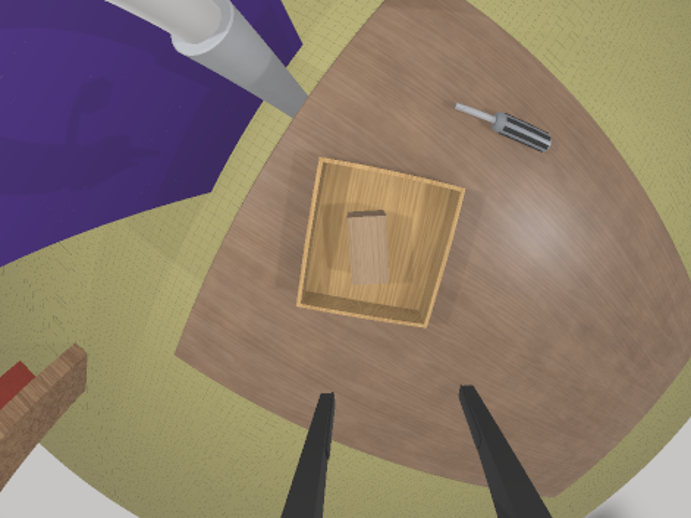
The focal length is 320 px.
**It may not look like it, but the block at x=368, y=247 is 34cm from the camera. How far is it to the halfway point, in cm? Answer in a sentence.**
That would be 17 centimeters.

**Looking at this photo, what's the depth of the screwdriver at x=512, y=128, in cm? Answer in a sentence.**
Along the camera's viewing axis, the screwdriver at x=512, y=128 is 30.7 centimeters out.

